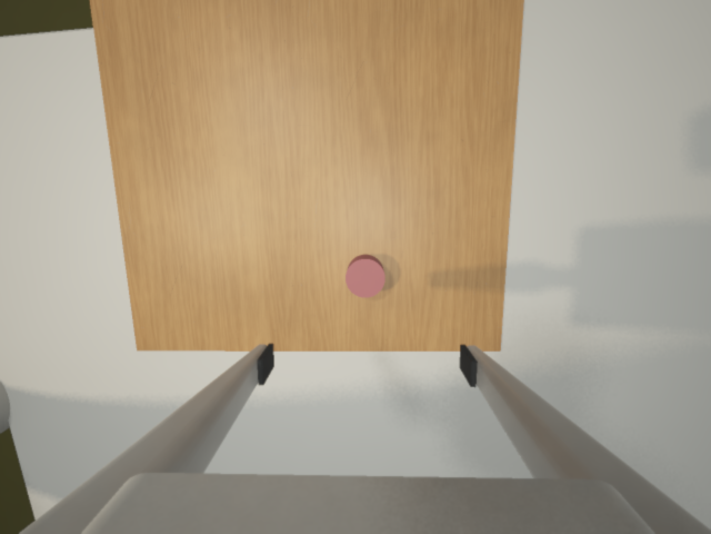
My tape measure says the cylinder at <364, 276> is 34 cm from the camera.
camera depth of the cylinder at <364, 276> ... 34 cm.
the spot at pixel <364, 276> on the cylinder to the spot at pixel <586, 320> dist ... 23.5 cm.
